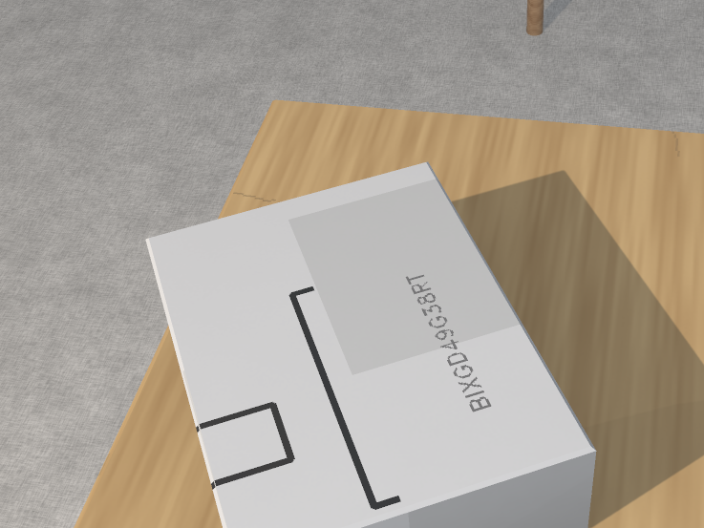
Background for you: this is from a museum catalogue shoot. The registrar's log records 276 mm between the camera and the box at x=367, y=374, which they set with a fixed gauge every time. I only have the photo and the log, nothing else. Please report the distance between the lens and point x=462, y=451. Depth: 258 mm.
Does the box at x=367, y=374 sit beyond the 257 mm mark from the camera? Yep
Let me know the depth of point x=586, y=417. 304 mm.
